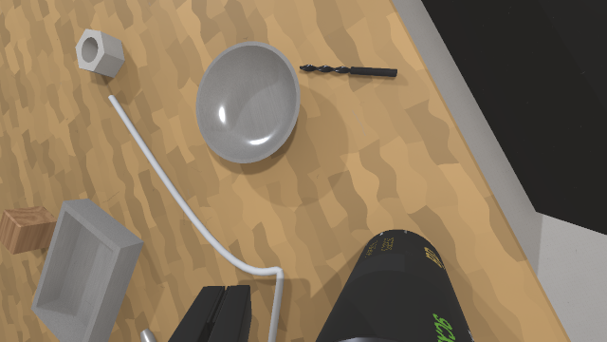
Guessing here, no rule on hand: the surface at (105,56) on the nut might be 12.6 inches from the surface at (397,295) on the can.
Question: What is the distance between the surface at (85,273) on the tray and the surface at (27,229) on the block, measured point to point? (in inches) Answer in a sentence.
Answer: Measured in 3D, the distance from the surface at (85,273) on the tray to the surface at (27,229) on the block is 3 inches.

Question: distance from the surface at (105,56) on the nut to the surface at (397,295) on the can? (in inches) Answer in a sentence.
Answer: The vector from the surface at (105,56) on the nut to the surface at (397,295) on the can has a length of 12.5 inches.

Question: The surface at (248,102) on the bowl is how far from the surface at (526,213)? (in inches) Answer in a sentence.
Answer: Measured point to point, the surface at (248,102) on the bowl and the surface at (526,213) are 38 inches apart.

